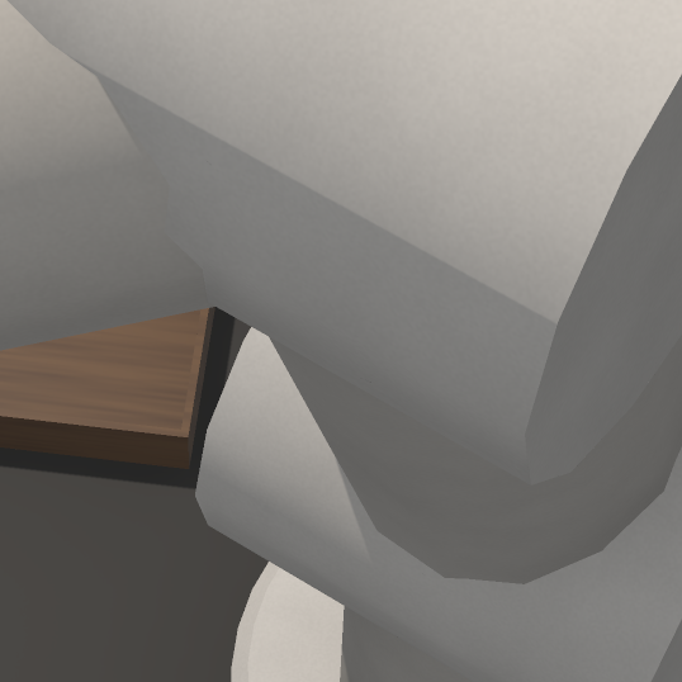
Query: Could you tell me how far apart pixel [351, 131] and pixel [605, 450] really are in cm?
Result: 18.1 cm
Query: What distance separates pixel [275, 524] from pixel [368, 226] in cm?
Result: 26.8 cm
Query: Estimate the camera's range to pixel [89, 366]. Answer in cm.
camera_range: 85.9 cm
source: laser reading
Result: 85.9 cm
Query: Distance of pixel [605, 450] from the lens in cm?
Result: 57.1 cm
